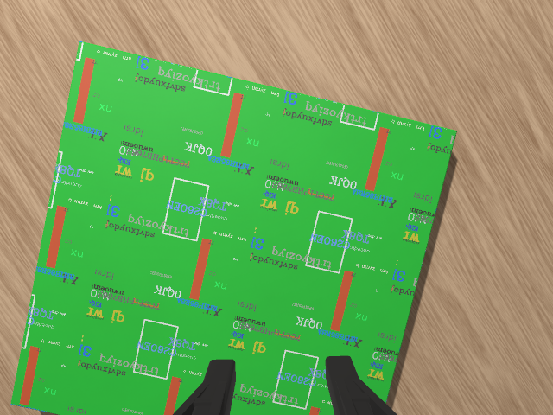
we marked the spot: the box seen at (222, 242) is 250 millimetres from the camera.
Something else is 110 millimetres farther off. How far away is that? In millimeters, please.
360 millimetres

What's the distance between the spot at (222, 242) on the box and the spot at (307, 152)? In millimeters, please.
about 78 millimetres

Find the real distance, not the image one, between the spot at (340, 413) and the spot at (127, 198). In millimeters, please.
about 189 millimetres

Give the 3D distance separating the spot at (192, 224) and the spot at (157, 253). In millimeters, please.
about 29 millimetres

